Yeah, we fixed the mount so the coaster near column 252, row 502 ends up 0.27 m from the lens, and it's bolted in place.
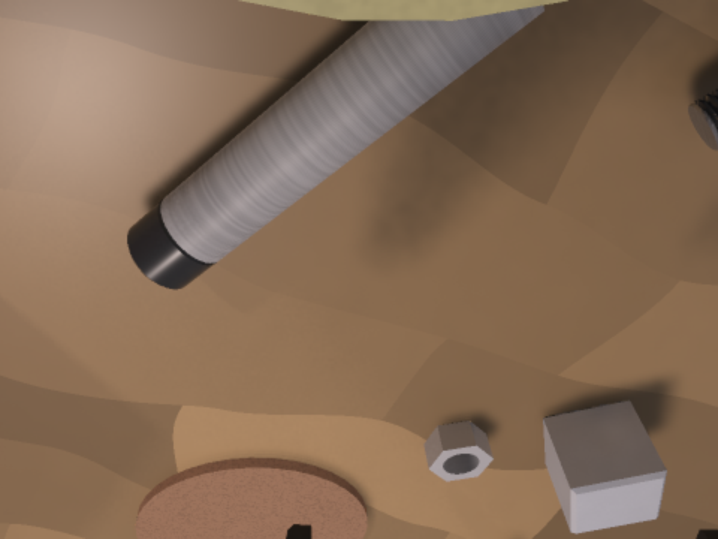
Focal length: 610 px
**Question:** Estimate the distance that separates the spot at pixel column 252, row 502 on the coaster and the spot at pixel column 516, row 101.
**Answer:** 0.2 m.

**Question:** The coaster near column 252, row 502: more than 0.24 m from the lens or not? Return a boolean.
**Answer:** True

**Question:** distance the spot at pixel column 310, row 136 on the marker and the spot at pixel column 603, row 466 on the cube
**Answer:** 0.17 m.

